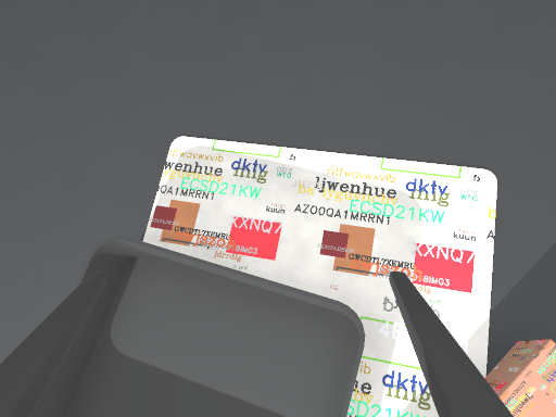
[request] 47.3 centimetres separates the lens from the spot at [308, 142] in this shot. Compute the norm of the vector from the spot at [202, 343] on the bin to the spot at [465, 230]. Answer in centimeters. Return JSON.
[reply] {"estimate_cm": 27.3}
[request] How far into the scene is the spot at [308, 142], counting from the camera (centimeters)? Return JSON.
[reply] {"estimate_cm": 47.3}
